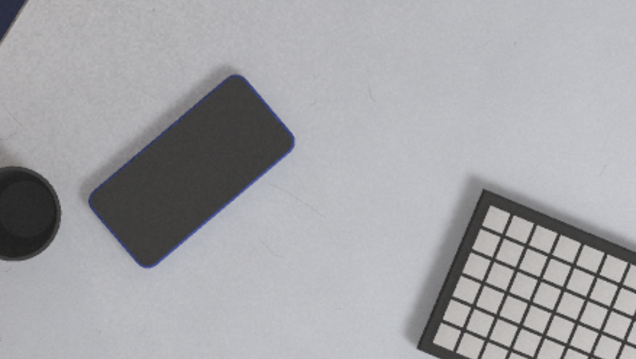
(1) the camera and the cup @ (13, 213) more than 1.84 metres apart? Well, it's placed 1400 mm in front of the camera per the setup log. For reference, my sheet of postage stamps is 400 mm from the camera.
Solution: no
